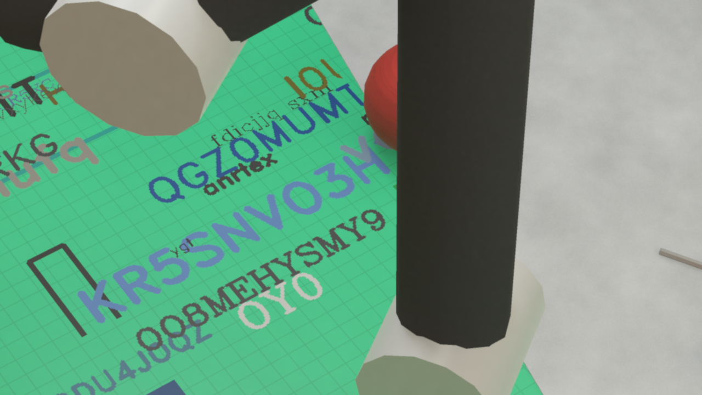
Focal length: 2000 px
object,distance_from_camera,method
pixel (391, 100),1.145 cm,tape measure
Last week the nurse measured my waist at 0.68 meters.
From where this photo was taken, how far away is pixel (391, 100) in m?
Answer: I think there's been a mix-up: it looks like 1.145 meters, not 1.145 cm.
